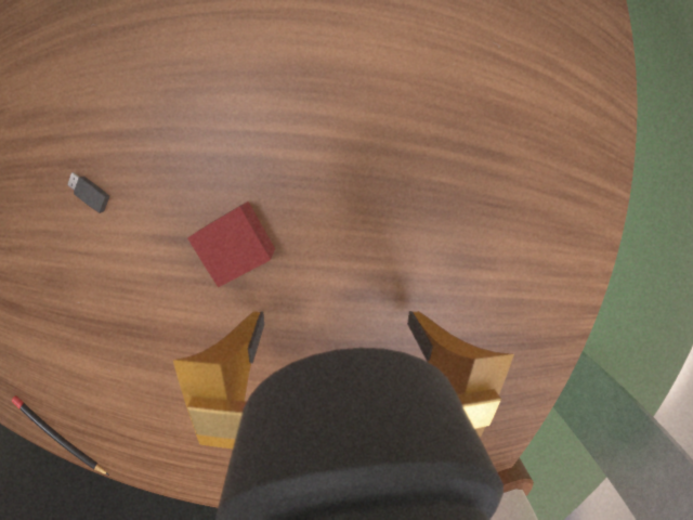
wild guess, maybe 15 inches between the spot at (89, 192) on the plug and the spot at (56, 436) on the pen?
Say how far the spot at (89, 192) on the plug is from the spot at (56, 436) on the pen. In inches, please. approx. 9.9 inches
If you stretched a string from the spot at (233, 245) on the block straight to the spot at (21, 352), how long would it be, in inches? approx. 9 inches
